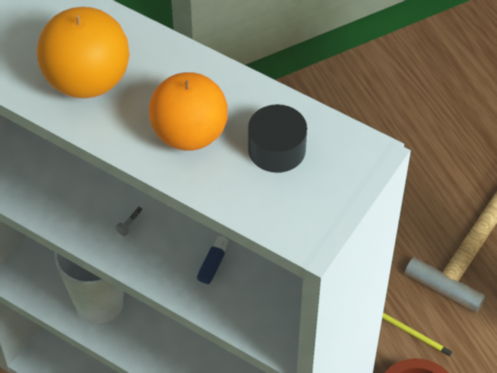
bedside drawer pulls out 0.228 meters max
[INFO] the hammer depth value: 1.826 meters
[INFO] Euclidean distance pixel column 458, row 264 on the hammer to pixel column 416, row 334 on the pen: 0.117 meters
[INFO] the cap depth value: 1.141 meters
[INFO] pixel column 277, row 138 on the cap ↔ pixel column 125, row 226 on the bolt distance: 0.276 meters
